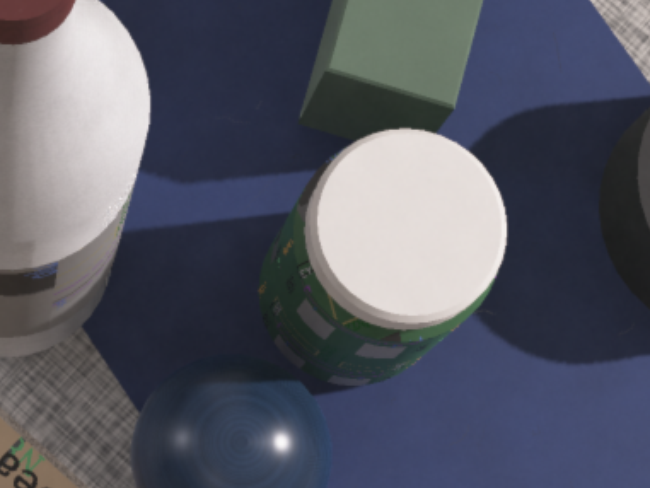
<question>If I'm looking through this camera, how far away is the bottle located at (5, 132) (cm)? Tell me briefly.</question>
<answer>Roughly 52.7 centimetres.</answer>
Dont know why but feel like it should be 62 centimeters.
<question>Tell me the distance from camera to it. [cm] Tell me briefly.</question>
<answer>Close to 52.7 centimetres.</answer>
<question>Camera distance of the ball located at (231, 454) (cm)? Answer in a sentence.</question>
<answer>The camera is 68.2 centimetres from the ball located at (231, 454).</answer>
